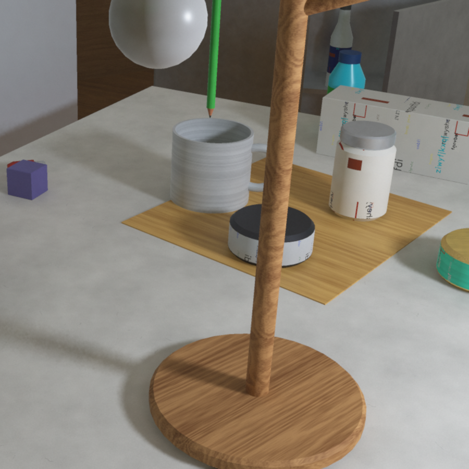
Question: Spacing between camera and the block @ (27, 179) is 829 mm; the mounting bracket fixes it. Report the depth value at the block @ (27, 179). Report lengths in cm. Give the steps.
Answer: Depth = 82.9 cm (as stated)
Answer: 82.9 cm
